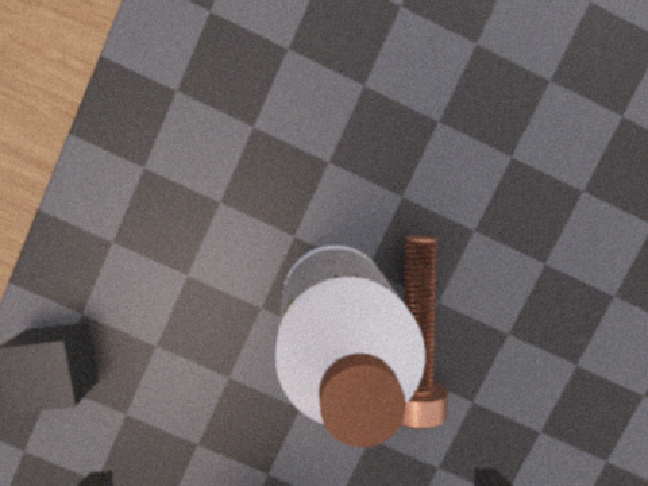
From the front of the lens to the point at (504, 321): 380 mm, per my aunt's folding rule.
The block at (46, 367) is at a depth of 331 mm.
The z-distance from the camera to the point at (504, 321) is 380 mm.
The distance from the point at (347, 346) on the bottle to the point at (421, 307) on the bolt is 132 mm.
